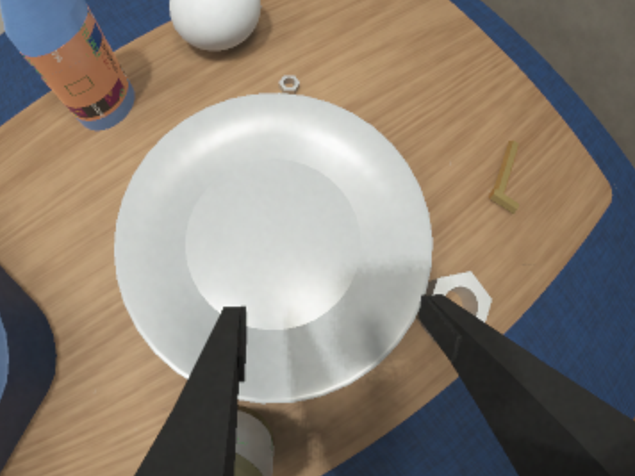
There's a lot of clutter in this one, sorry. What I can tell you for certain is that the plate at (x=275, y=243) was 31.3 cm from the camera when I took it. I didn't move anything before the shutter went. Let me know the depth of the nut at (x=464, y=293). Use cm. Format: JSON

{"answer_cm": 31}

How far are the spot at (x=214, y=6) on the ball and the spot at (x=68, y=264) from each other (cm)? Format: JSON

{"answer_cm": 26.9}

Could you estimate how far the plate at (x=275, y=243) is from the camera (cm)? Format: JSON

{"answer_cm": 31.3}

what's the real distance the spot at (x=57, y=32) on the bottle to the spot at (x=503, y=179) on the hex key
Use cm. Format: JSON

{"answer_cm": 40}

